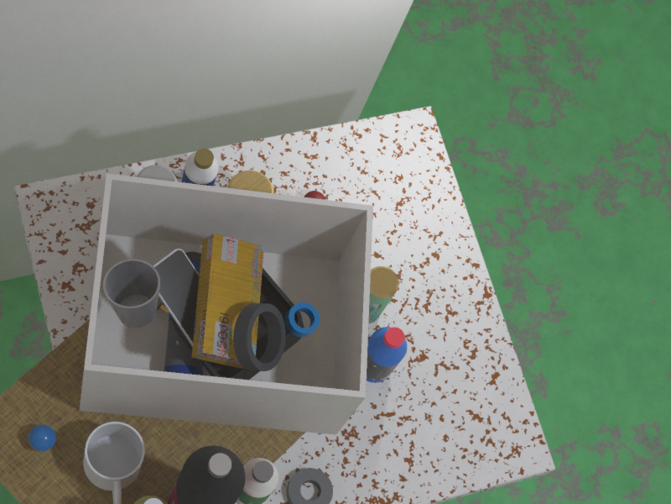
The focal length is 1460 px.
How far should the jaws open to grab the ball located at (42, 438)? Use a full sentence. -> Measured across, the ball located at (42, 438) comes to 0.04 metres.
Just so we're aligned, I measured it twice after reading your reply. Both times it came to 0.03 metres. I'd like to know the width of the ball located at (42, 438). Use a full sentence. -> The width across the ball located at (42, 438) works out to 0.03 metres.
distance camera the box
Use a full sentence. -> The box is at a depth of 1.7 metres.
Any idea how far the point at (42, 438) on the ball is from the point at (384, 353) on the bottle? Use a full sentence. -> The vector from the point at (42, 438) on the ball to the point at (384, 353) on the bottle has a length of 0.42 metres.
